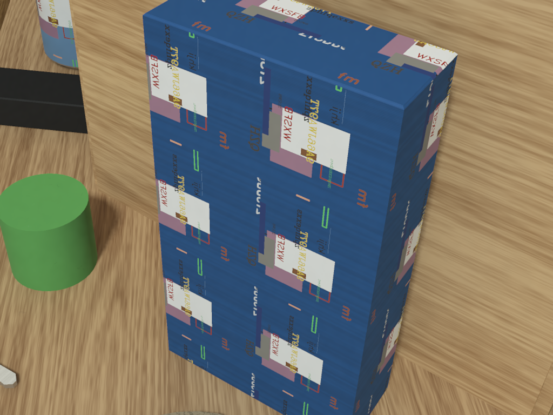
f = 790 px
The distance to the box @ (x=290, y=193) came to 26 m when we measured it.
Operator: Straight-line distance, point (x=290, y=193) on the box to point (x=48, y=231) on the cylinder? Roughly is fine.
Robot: 15 cm.
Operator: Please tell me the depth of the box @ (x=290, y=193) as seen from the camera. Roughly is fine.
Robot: Roughly 26 cm. The 26 m figure must have the wrong number or unit.
